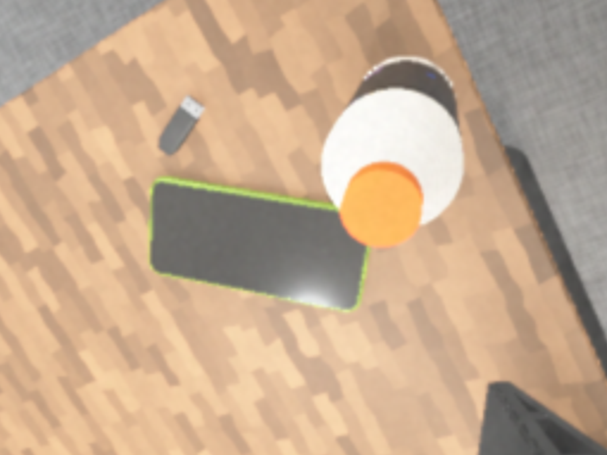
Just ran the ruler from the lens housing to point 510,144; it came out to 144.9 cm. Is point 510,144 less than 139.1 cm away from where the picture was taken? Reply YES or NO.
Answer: NO
